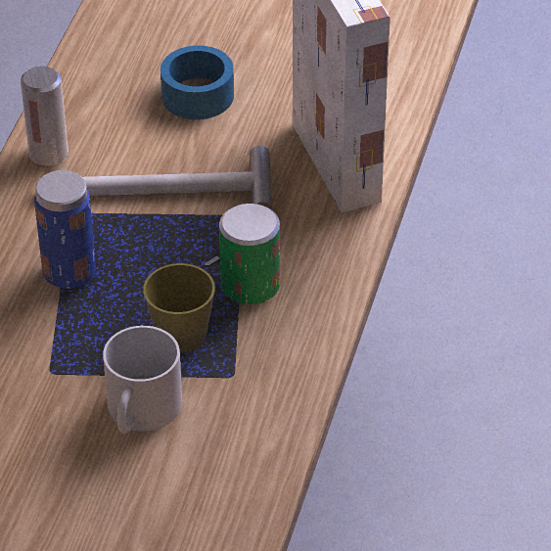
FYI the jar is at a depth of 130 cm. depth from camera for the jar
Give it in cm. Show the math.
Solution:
Distance = 130.0 cm (from the question)
So the depth is 130.0 cm.
